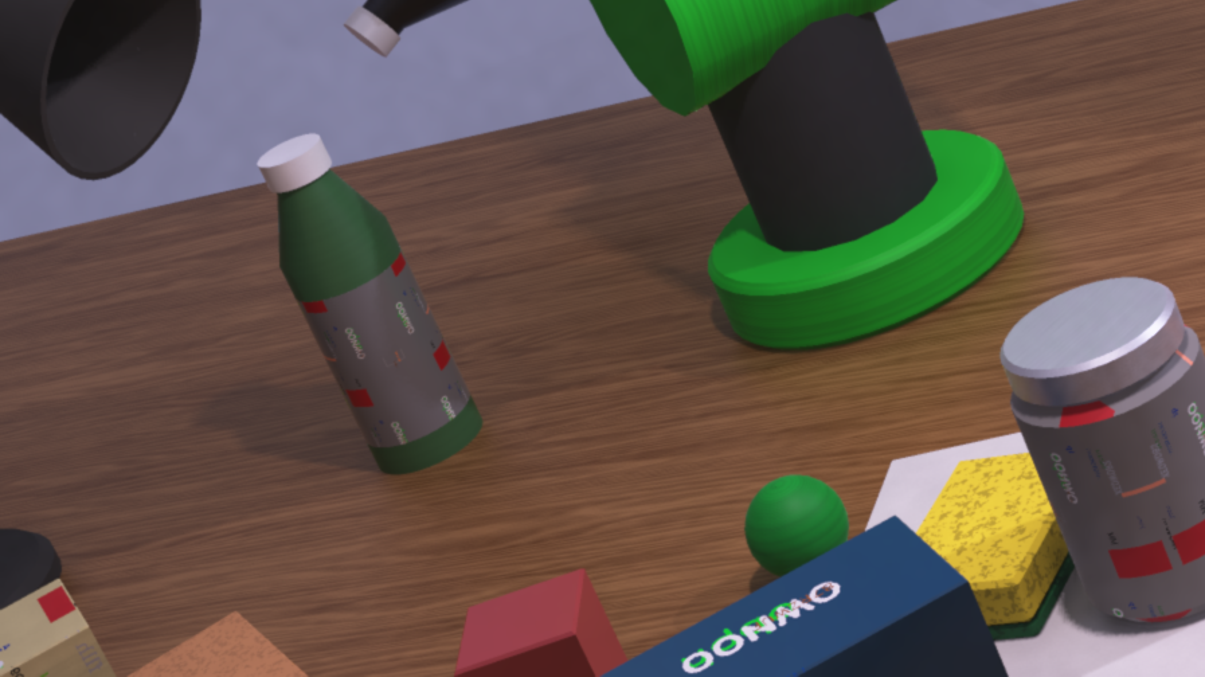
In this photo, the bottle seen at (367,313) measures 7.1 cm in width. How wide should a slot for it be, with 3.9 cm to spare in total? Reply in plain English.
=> That would be 11 cm.
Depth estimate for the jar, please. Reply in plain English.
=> That's 148.8 cm.
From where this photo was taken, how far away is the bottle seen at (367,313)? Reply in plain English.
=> That's 198.2 cm.
